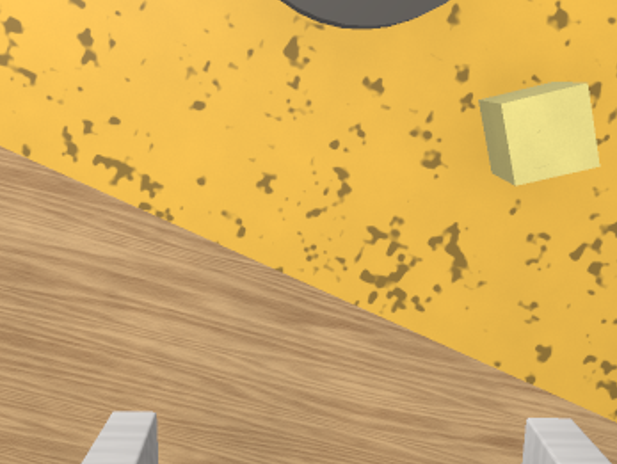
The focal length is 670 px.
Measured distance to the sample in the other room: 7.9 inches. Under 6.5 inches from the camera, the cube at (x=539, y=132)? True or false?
false
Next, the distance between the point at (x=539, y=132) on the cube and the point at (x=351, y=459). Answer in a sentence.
A string stretched from the point at (x=539, y=132) on the cube to the point at (x=351, y=459) would measure 6.8 inches.
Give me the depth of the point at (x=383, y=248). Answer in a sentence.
In camera coordinates, the point at (x=383, y=248) has a depth of 11.6 inches.
